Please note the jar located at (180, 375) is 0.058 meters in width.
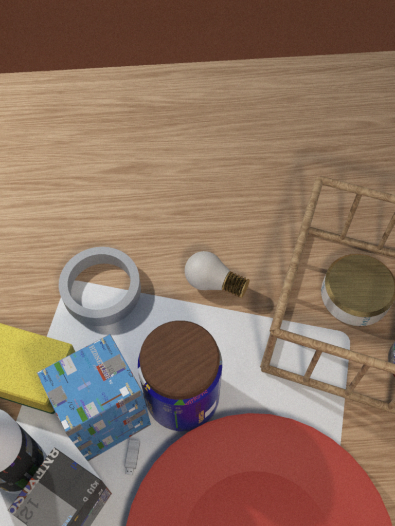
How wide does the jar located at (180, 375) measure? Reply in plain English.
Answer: It's 0.058 meters, as stated.
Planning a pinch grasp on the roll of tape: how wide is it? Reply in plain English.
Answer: 0.07 meters
